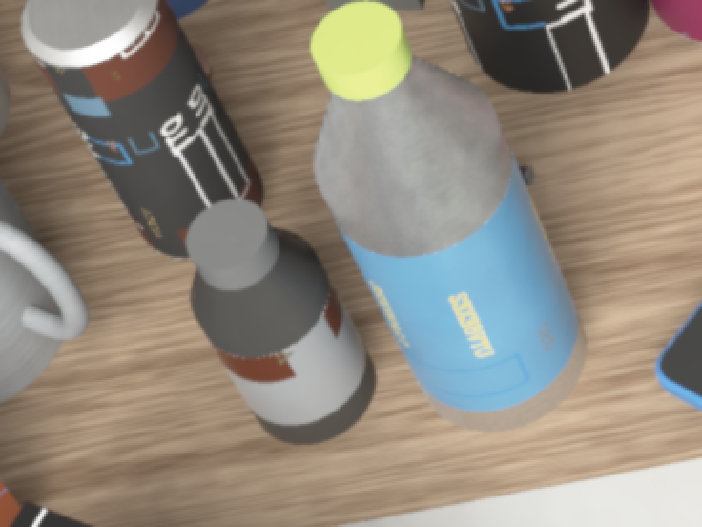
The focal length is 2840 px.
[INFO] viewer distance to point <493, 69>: 1118 millimetres
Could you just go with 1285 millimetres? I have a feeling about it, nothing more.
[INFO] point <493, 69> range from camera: 1118 millimetres
